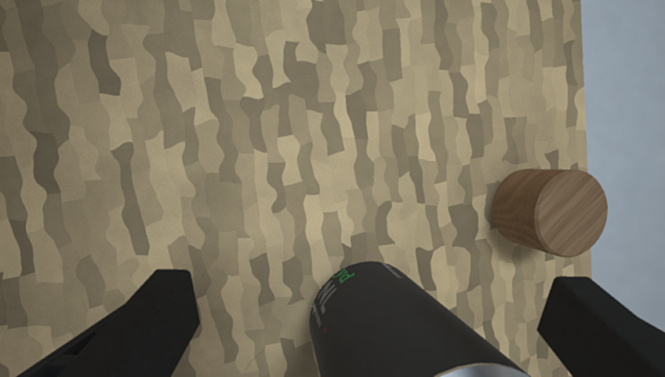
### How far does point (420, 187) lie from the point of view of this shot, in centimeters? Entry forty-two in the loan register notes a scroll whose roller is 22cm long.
~19.8cm

